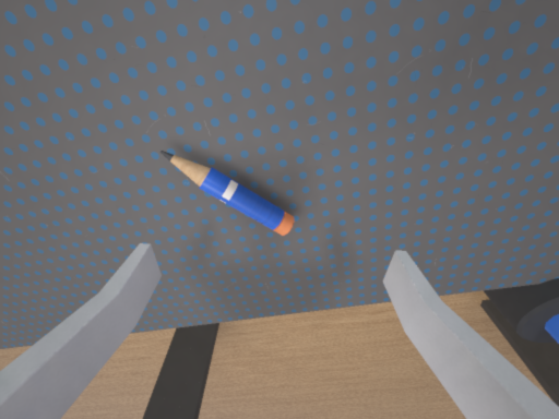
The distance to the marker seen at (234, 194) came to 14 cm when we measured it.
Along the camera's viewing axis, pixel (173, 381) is 106 cm out.
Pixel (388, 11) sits 10 cm from the camera.
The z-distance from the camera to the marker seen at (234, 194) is 14 cm.
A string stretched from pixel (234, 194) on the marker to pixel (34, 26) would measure 11 cm.
